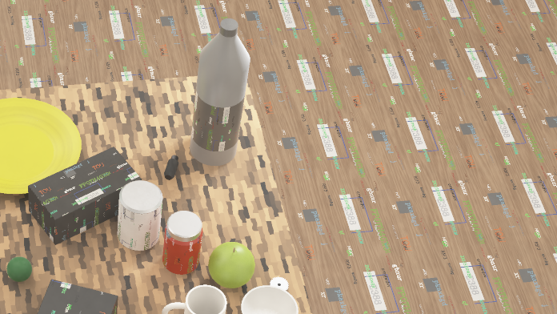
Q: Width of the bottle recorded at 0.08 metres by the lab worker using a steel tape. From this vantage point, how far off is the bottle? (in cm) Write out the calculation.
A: Physical size = 8.0 cm (given)
Edge pixels: (196, 88), (244, 95)
Apparent size = sqrt((244 - 196)**2 + (95 - 88)**2) = 49 px
Focal length ~ 1310 px
Distance = focal length * physical size / apparent size = 1310 * 8.0 / 49 = 213.9 cm
